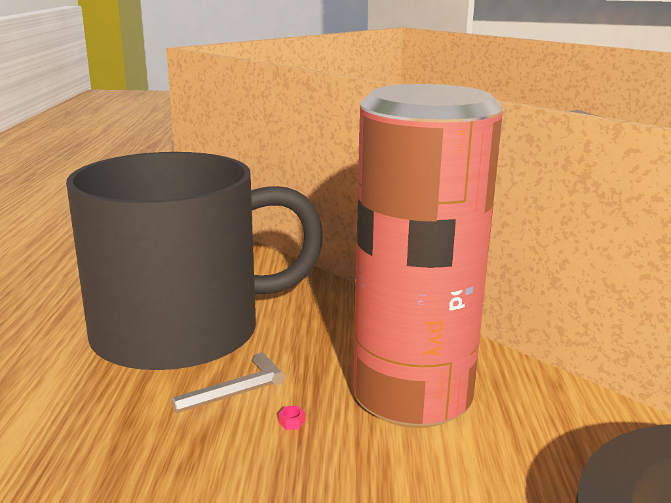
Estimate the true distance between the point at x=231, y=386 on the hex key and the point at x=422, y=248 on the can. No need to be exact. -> 4 inches.
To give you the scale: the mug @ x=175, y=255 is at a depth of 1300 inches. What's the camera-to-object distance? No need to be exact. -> About 12 inches, going by the photo. Is 1300 inches a typo?
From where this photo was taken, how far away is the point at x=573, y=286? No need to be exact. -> 13 inches.
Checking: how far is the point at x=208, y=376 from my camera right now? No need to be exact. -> 13 inches.
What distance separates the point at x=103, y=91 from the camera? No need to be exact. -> 40 inches.
